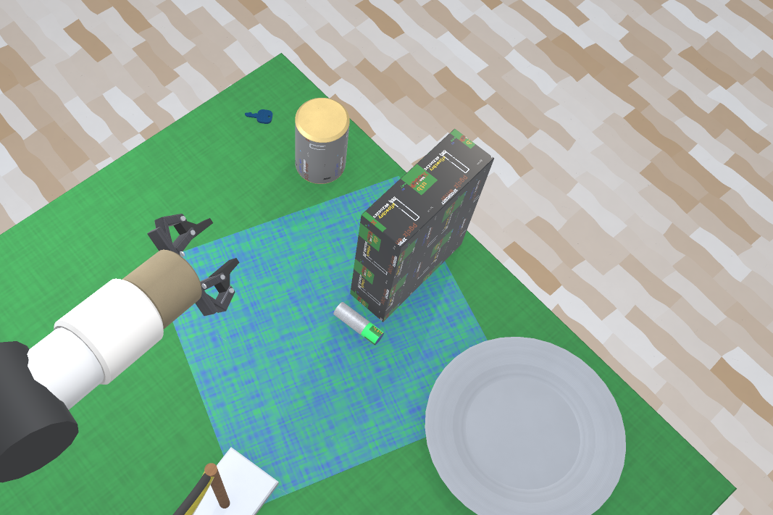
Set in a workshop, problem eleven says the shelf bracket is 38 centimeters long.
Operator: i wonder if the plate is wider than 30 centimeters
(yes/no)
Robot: No.
